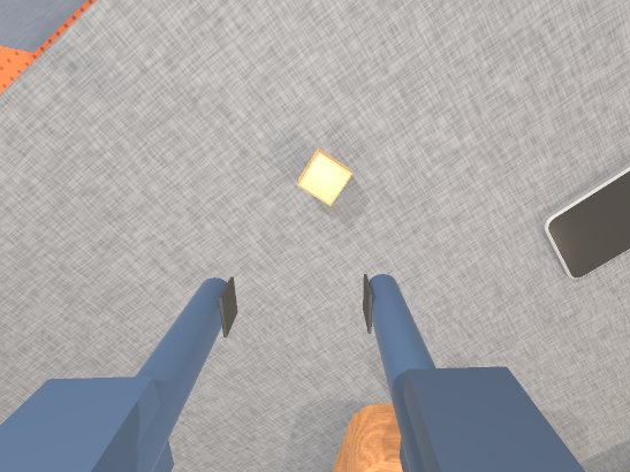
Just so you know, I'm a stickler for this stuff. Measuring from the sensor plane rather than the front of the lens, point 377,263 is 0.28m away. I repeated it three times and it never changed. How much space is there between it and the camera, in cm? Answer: 28
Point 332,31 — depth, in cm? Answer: 22
